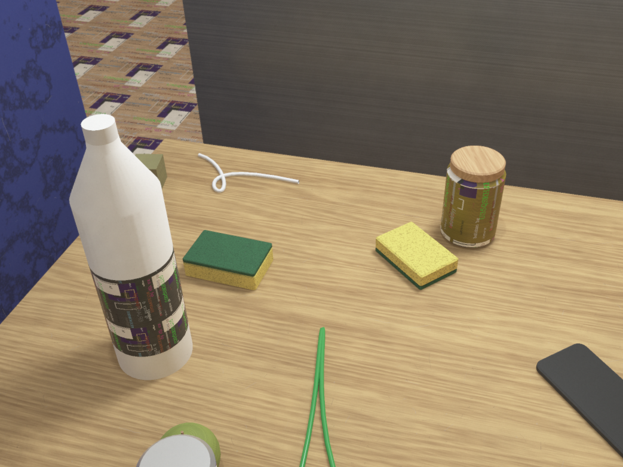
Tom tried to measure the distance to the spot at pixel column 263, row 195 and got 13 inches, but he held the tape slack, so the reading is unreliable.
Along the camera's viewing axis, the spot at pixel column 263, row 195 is 42.3 inches out.
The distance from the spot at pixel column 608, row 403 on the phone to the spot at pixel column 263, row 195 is 22.8 inches.
